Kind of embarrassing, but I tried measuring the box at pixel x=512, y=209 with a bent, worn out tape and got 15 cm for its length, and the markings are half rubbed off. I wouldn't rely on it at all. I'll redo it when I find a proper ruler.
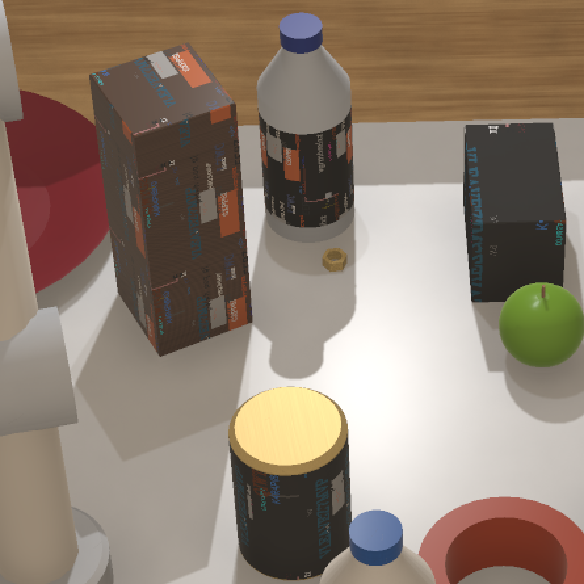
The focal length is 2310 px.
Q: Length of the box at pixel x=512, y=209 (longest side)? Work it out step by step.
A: Distance from the camera ≈ 166.9 cm
Edge pixels: (510, 124), (518, 288)
Size in pixels = √((518 - 510)² + (288 - 124)²) = 164 px
Actual size = distance from the camera · size in pixels / focal length = 166.9 · 164 / 2310 = 11.8 cm
